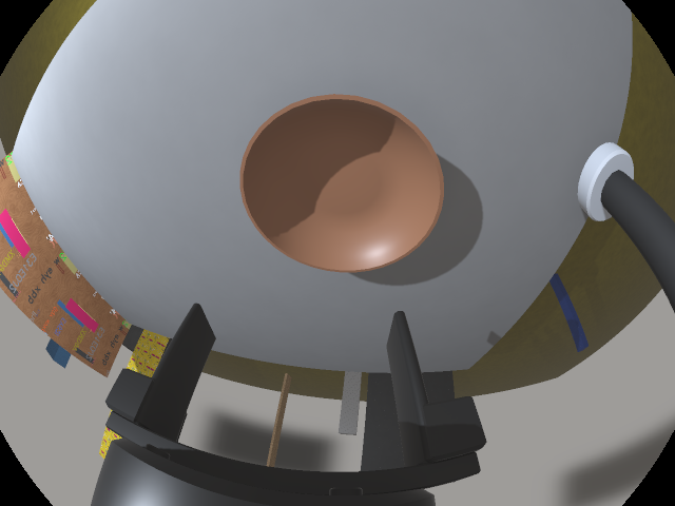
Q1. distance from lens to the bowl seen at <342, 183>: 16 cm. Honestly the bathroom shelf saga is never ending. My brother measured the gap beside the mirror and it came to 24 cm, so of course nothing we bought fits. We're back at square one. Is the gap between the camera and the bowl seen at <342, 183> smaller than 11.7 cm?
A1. No.

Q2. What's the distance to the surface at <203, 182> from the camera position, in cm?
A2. 17.2 cm.

